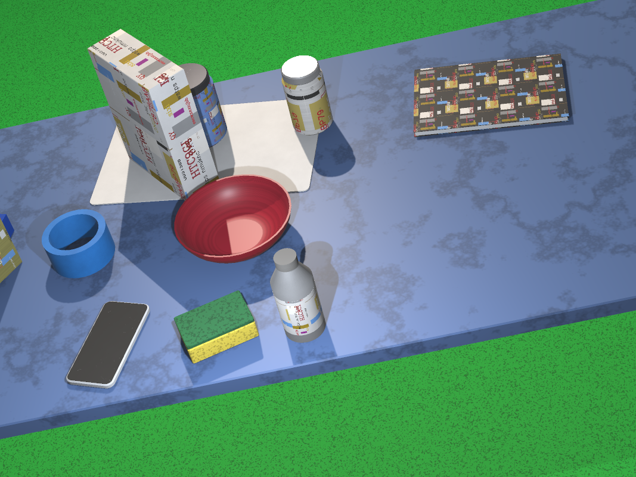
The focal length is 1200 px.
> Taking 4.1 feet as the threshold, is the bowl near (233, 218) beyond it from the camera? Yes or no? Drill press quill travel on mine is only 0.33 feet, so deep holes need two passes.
Yes.
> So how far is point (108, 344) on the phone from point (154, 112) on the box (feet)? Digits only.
1.1
